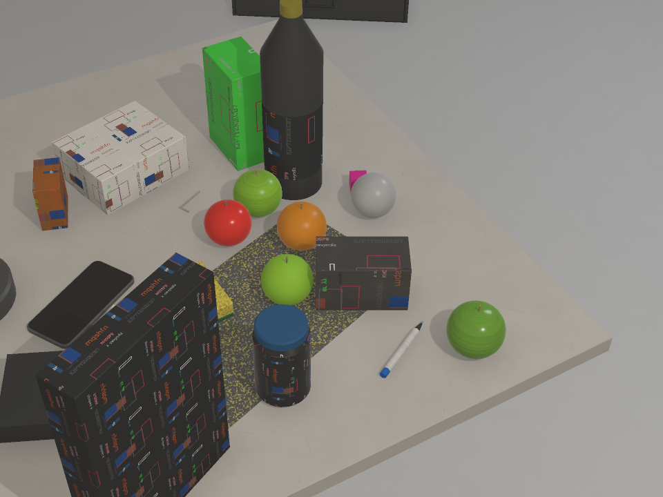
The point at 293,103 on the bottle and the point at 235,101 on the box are 4.7 inches apart.
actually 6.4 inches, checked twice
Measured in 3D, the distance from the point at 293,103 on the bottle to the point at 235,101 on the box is 6.4 inches.
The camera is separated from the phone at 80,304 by 73.1 inches.
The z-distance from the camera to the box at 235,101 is 79.9 inches.
